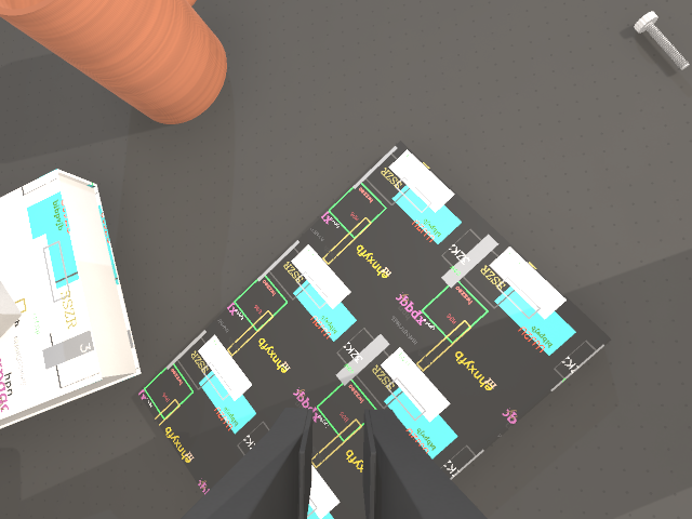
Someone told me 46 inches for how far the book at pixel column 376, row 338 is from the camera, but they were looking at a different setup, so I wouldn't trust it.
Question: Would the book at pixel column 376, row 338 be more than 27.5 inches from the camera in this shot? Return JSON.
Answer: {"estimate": false}

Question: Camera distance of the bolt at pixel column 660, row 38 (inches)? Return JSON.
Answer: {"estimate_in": 8.6}

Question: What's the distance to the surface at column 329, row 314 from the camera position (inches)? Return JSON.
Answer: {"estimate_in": 9}

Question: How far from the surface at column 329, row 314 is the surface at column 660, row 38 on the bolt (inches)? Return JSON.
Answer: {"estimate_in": 8.3}

